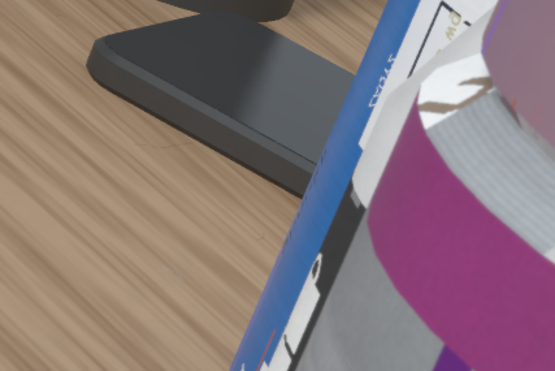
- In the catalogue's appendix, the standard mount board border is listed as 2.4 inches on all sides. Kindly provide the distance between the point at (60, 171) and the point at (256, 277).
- 1.7 inches
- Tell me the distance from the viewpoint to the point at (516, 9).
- Estimated at 10.5 inches.
